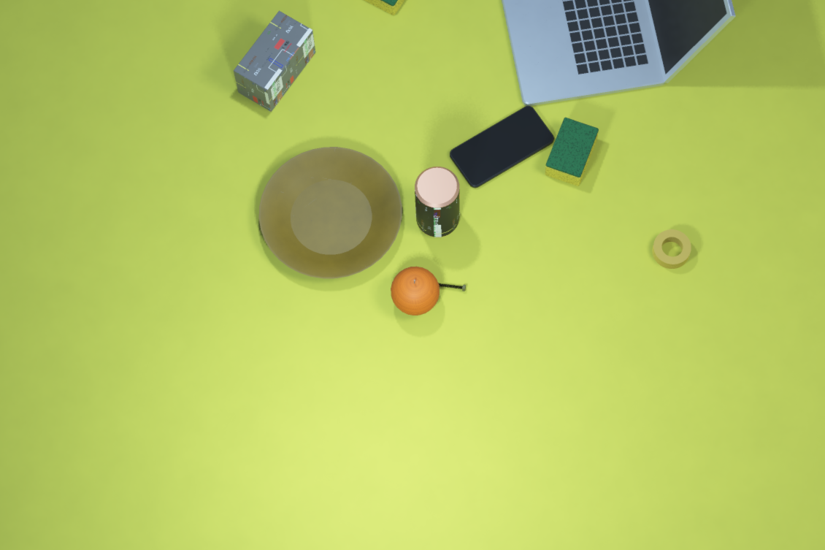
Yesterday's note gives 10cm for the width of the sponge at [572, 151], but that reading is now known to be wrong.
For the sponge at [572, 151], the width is 6cm.
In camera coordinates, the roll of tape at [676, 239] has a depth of 301cm.
